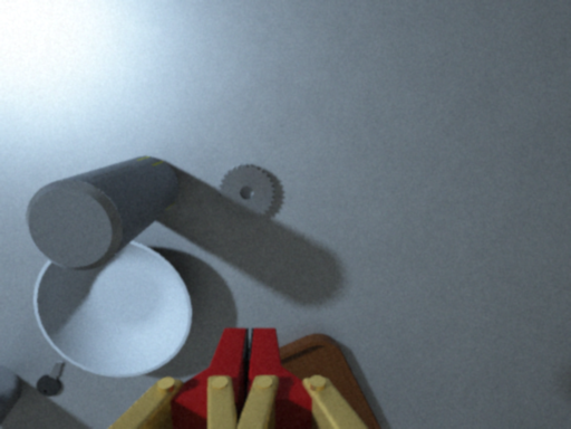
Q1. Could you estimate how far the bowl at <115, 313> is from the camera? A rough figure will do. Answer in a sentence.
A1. That's 14 inches.

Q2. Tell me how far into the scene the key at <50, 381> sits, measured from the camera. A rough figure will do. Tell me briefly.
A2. 15 inches.

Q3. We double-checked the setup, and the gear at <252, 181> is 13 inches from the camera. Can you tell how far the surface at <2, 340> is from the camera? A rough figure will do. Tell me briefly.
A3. 15 inches.

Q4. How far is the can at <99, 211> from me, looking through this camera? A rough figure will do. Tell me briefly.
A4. Depth: 8 inches.

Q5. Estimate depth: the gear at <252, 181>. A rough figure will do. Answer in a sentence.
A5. The depth is 13 inches.

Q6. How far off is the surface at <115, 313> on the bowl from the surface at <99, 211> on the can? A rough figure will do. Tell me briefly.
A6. Straight line: 8 inches.

